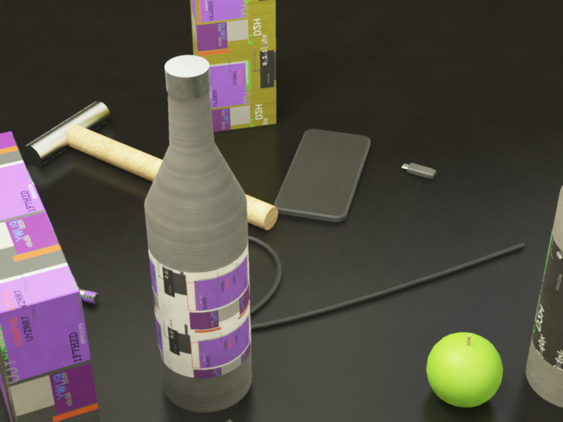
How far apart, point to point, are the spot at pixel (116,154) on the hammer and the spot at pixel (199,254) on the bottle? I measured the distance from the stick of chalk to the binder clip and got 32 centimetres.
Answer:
39.3 centimetres
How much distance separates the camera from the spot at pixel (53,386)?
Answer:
73.9 centimetres
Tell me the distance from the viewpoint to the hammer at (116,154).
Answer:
113 centimetres
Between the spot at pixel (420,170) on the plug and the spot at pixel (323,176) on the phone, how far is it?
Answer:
10.4 centimetres
